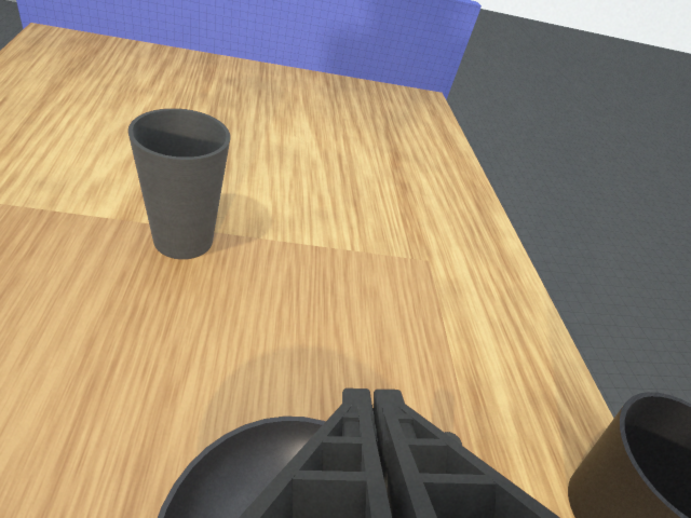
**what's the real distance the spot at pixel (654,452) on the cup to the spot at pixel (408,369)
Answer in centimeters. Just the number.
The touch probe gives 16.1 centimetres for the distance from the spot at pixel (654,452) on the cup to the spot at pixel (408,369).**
16.1

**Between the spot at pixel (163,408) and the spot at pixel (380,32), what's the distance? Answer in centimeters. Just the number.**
57.8

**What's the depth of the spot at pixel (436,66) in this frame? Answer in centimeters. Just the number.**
71

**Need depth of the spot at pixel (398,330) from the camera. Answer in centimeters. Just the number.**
37.4

